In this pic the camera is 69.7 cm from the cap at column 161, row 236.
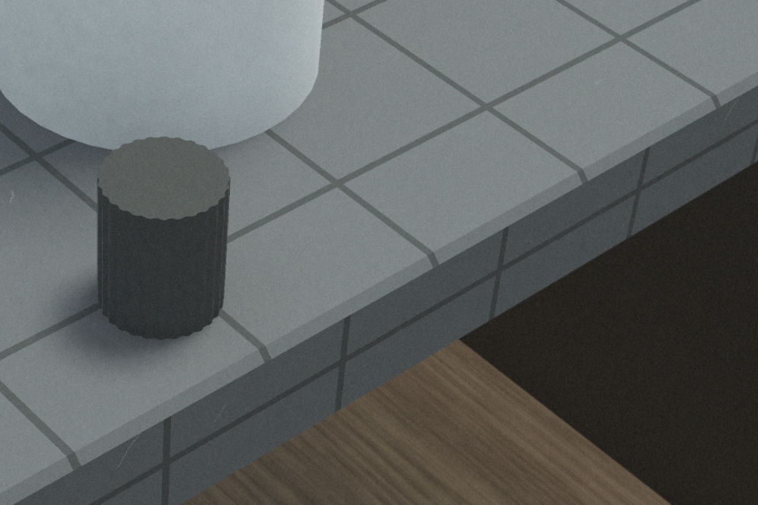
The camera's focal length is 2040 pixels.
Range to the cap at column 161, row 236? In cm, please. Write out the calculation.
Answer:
Distance from the camera ≈ 69.7 cm (your figure)
So the depth is 69.7 cm.
